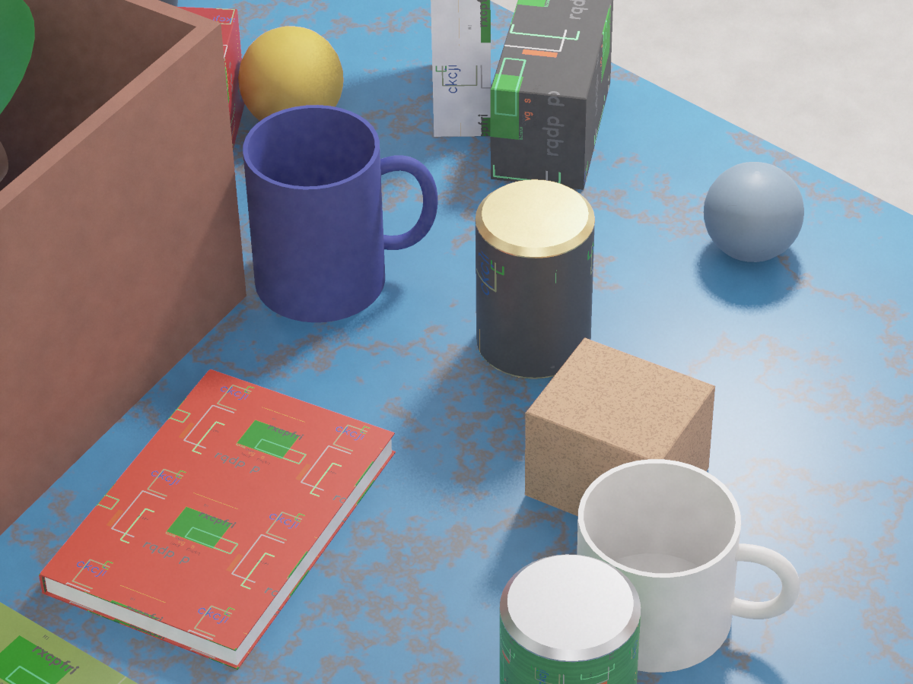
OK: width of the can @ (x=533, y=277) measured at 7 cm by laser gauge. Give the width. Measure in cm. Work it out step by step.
True size ≈ 7.0 cm (from the question)
So the width is 7.0 cm.
